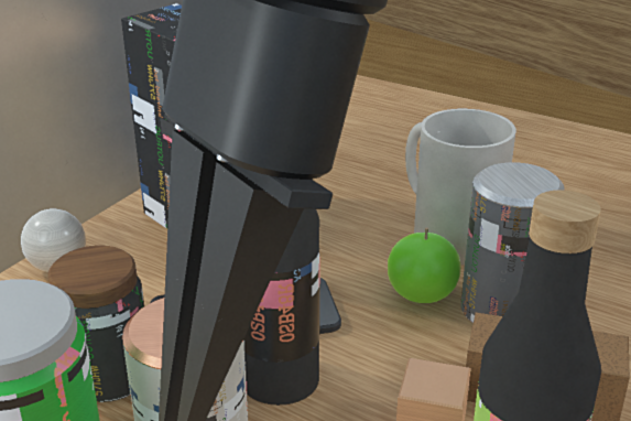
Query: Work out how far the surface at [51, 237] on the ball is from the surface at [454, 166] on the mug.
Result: About 347 millimetres.
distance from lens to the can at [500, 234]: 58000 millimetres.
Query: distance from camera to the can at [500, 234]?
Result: It looks closer to 673 millimetres, so I'd double-check that 58000 millimetres.
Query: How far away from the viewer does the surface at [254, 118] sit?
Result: About 274 millimetres.
